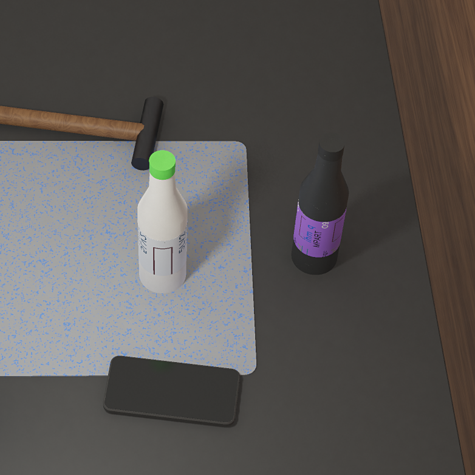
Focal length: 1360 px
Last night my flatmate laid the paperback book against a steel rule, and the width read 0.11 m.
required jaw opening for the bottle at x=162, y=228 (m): 0.06
